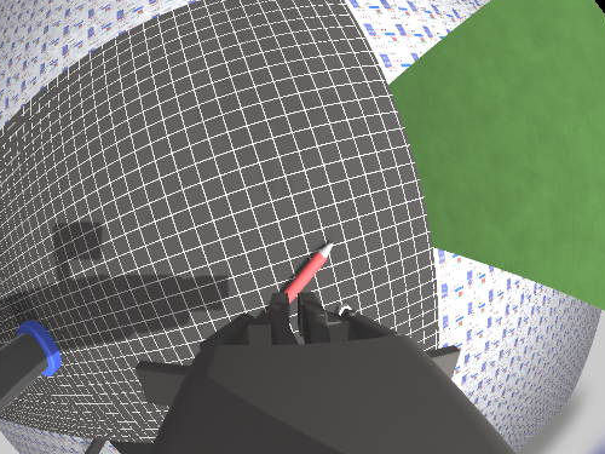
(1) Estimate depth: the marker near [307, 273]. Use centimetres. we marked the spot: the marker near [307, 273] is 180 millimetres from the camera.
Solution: 18cm
